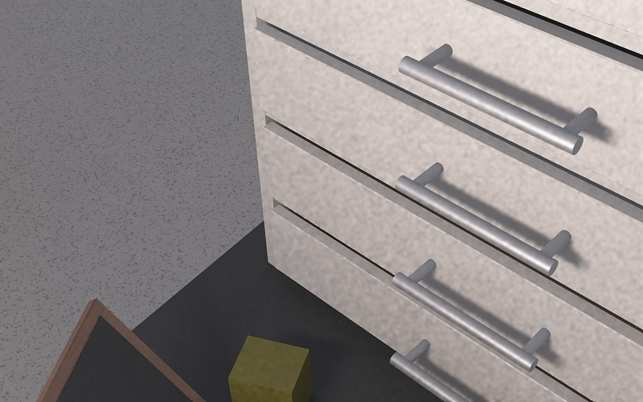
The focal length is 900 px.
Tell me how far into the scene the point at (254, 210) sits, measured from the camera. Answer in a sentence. It's roughly 2.25 meters from the lens.
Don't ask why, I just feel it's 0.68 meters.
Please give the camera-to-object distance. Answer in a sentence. It's roughly 2.25 meters from the lens.
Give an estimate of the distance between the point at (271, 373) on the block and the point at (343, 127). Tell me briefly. 0.21 meters
